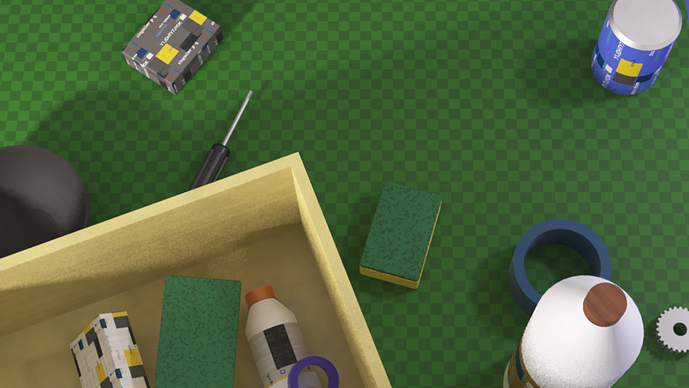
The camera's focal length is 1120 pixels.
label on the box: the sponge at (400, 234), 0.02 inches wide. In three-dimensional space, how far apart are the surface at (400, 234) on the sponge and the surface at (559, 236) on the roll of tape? My estimate is 6.4 inches.
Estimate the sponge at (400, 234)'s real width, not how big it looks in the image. It looks closer to 2.5 inches, so I'd double-check that 0.02 inches.
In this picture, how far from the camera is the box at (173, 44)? 48.6 inches from the camera.
